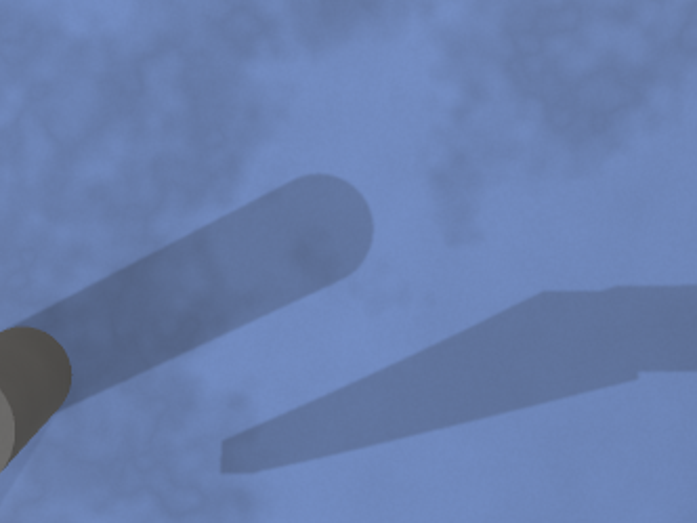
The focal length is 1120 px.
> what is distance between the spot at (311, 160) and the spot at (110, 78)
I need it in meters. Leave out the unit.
0.045
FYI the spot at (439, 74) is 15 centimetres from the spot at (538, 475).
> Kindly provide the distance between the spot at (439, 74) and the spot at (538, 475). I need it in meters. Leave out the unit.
0.15
